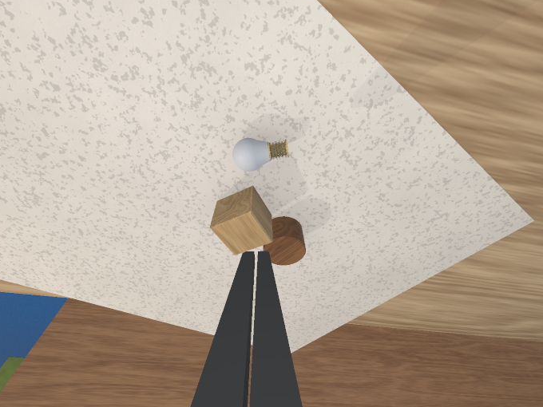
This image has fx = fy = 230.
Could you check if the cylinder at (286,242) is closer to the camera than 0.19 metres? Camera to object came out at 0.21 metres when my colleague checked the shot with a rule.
No
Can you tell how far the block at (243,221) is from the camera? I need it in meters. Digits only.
0.18
